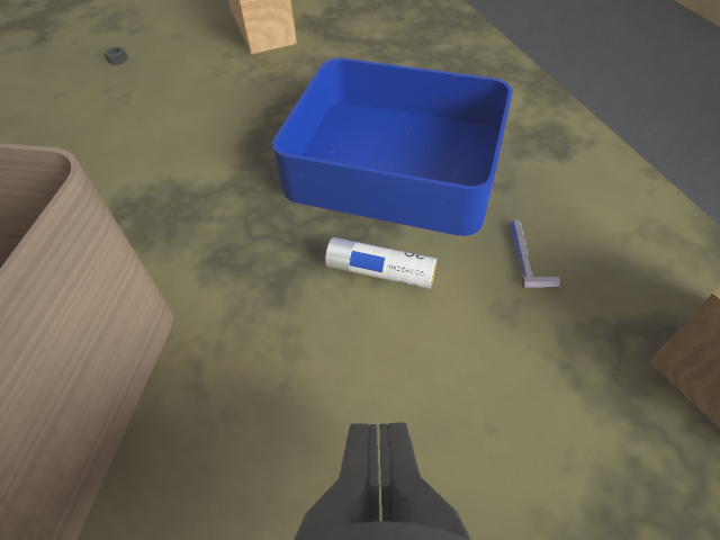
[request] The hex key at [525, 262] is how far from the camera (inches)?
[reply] 9.1 in.
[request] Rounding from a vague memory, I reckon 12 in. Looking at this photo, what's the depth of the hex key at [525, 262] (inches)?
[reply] 9.1 in.
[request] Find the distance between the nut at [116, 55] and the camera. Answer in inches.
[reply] 13.9 in.
